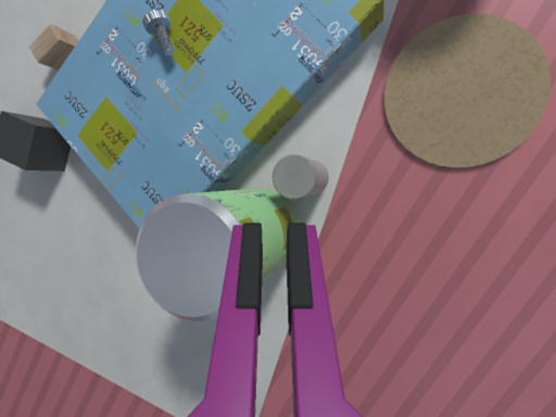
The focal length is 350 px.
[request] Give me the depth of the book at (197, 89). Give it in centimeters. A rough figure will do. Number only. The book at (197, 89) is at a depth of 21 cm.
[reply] 21
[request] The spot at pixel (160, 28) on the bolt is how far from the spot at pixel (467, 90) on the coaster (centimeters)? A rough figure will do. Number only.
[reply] 18
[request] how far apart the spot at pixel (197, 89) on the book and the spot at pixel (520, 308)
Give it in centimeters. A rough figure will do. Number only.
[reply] 23
